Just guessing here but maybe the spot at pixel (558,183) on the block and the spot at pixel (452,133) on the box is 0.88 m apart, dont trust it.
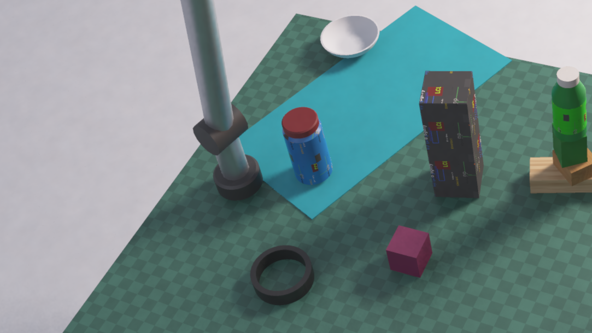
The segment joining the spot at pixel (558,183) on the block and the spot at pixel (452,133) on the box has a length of 0.19 m.
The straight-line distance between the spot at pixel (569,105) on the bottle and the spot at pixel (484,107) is 0.3 m.
